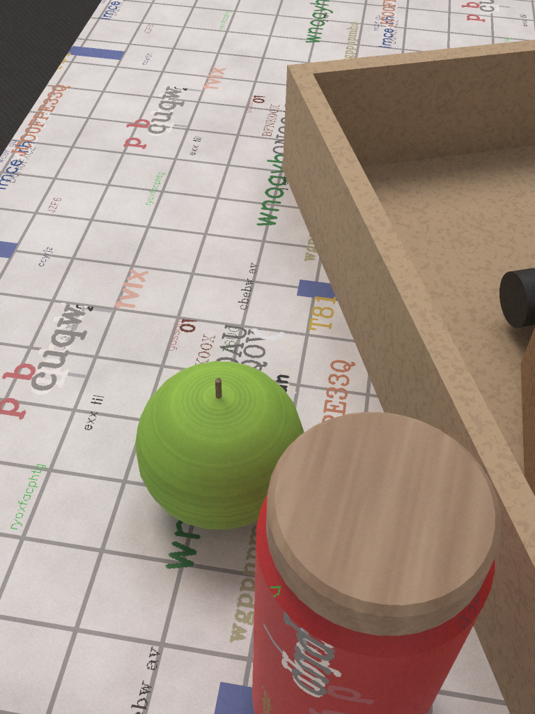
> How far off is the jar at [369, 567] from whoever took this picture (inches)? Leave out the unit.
7.7
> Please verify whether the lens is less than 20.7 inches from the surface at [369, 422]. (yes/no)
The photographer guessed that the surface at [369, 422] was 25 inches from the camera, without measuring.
yes
